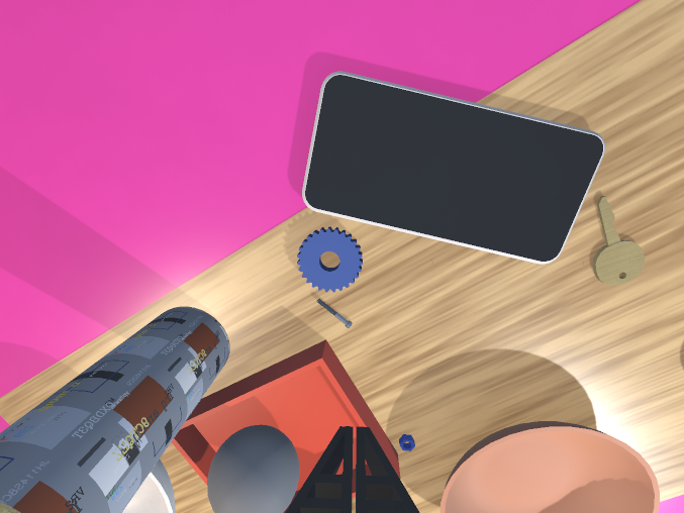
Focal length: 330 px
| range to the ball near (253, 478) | 18.7 centimetres |
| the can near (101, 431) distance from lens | 12.2 centimetres |
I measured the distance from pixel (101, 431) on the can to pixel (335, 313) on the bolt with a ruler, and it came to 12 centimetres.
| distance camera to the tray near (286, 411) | 22.4 centimetres |
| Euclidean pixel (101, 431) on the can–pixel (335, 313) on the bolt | 12 centimetres |
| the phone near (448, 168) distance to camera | 17 centimetres |
